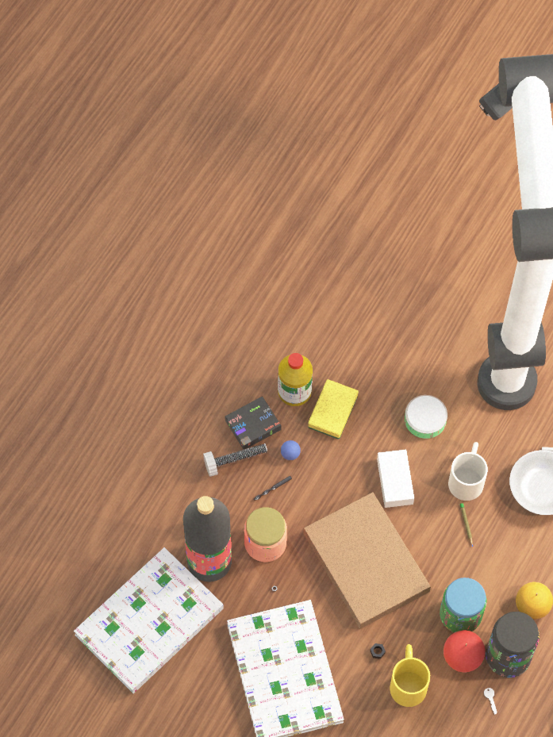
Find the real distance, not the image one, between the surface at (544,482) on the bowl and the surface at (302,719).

0.69 meters

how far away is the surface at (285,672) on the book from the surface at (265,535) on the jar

0.26 meters

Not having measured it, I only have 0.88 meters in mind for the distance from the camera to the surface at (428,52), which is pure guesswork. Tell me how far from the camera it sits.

4.62 meters

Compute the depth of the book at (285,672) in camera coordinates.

4.01 meters

